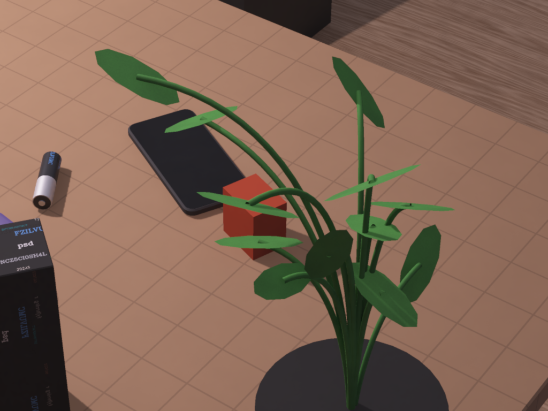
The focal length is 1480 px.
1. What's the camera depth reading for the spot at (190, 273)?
approx. 1305 millimetres
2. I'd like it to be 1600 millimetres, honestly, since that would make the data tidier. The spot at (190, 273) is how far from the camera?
approx. 1305 millimetres
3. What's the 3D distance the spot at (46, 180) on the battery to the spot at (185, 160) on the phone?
approx. 134 millimetres
